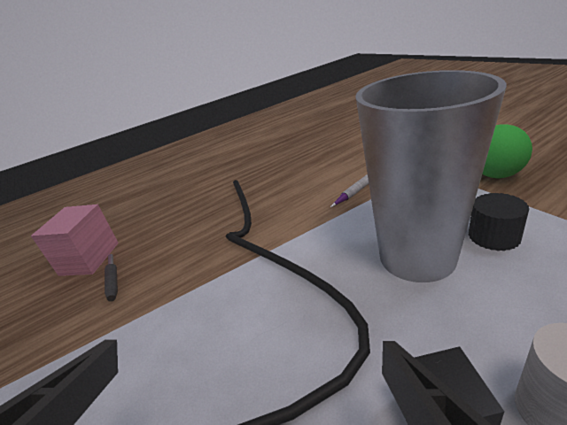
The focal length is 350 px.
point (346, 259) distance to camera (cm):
23.6
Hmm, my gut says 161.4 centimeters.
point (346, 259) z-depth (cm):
23.6
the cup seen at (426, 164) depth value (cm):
15.9
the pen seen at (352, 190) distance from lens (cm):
29.8
